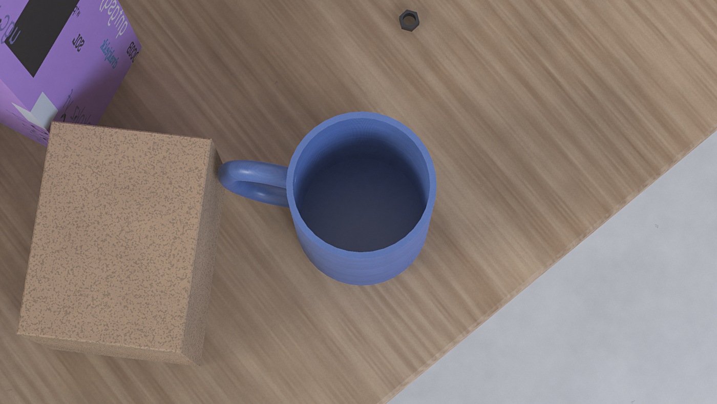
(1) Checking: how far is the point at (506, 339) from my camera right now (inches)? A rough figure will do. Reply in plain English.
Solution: I'd estimate 54 inches.
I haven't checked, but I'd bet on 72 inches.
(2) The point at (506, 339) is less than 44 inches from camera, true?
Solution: no
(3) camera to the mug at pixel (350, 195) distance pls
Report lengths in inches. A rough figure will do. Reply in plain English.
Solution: Depth: 28 inches.
